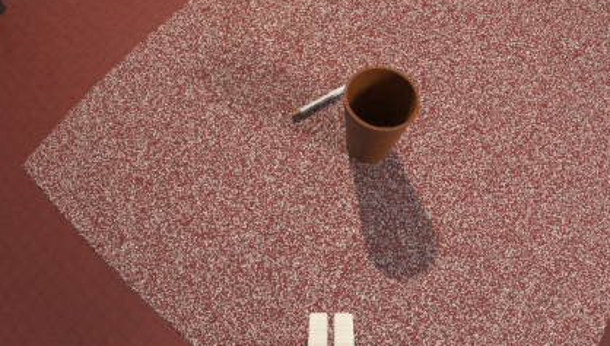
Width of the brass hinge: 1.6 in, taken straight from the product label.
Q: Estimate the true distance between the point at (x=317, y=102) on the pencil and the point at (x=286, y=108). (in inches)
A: Estimated: 1.4 in.
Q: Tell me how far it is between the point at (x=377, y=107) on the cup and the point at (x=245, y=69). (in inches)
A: They're about 6.8 in apart.
